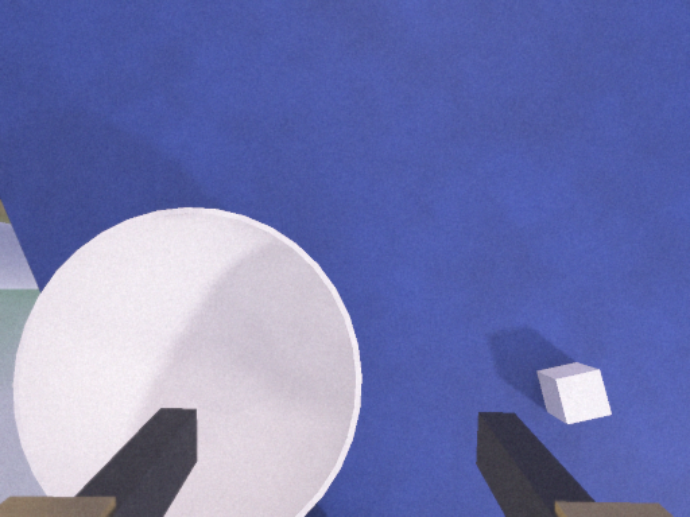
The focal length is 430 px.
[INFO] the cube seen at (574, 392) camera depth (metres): 0.266
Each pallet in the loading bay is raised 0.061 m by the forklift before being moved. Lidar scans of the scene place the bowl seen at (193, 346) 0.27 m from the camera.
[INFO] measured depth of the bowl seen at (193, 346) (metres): 0.27
